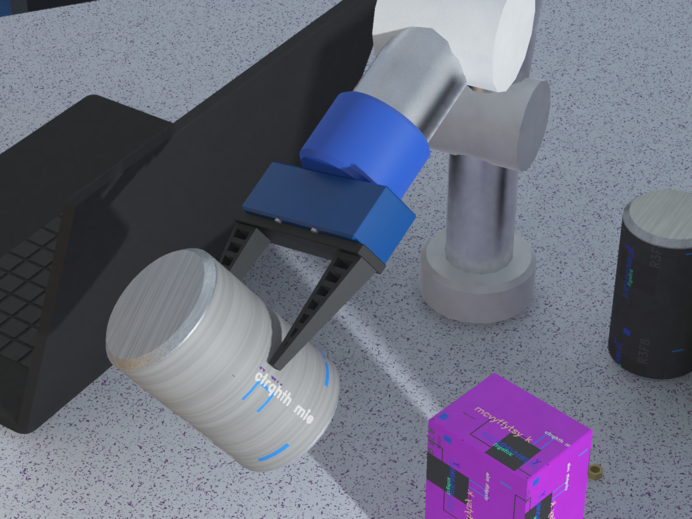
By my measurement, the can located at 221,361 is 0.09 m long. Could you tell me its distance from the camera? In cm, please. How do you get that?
Physical span = 9.0 cm (given)
Edges: (129, 284), (320, 436)
Span in the image = sqrt((320 - 129)^2 + (436 - 284)^2) = 244 px
Focal length ≈ 1760 px
Distance = focal length * physical span / span in the image = 1760 * 9.0 / 244 = 64.9 cm
